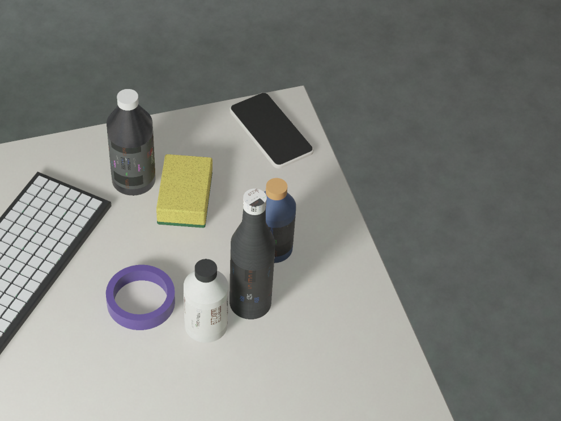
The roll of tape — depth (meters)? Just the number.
1.78
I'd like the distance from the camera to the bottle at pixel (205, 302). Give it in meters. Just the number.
1.66
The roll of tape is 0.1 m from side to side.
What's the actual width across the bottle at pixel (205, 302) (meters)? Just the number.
0.06
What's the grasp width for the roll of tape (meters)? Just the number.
0.1
